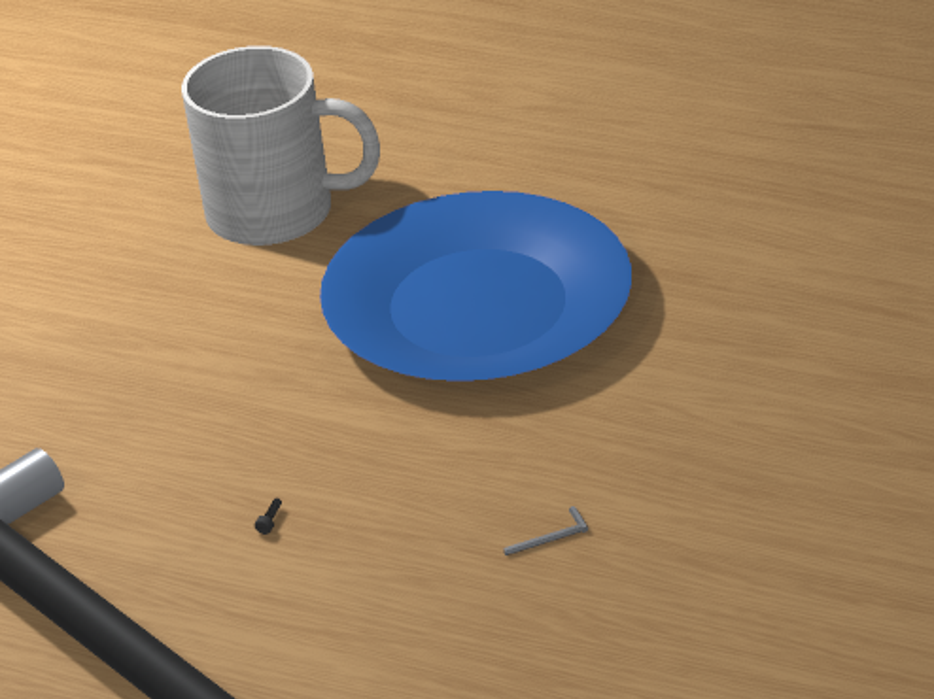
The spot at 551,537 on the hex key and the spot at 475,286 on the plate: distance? About 0.22 metres apart.
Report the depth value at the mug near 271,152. I'd say 1.53 metres.
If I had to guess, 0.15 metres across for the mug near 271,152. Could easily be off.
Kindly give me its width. roughly 0.11 metres
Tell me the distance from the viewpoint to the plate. I'd estimate 1.53 metres.
